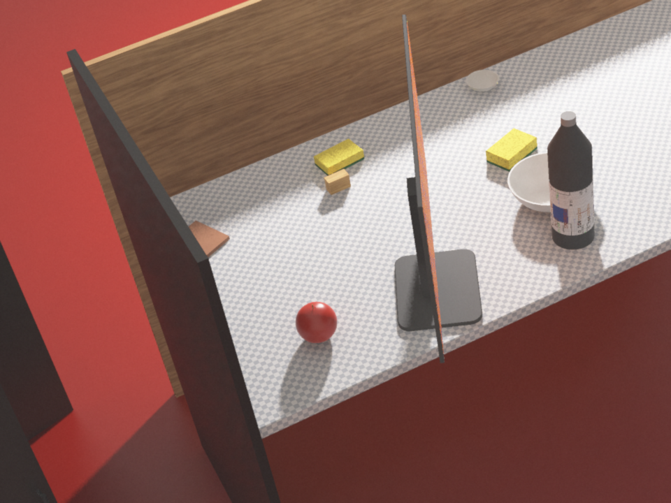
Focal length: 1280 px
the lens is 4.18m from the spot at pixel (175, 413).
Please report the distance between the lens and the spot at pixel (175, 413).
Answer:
4.18m
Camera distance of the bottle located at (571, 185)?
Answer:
2.92m
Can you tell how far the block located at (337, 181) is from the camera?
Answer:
3.33m
